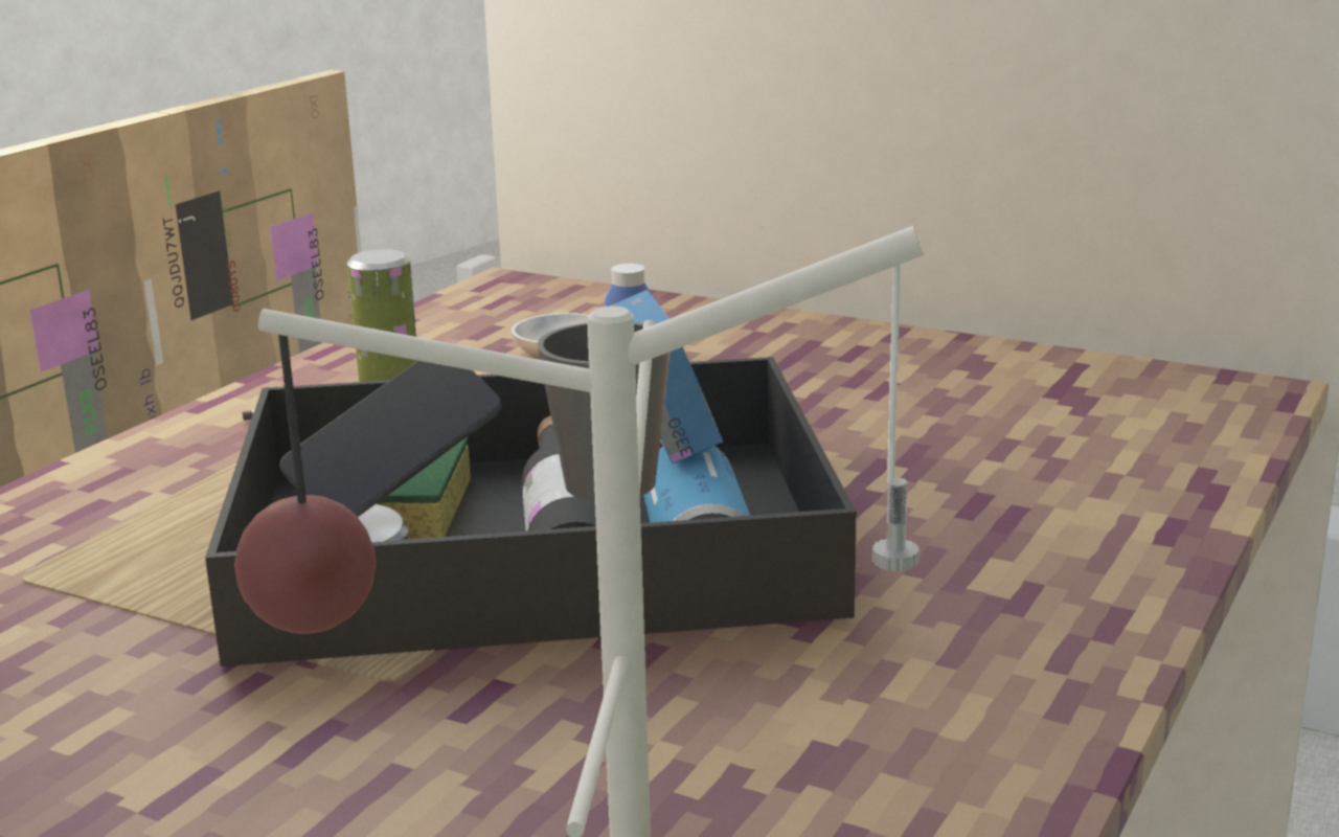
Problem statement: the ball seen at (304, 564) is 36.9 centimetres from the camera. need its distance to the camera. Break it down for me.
Depth ≈ 36.9 cm (from the question)
So the depth is 36.9 cm.
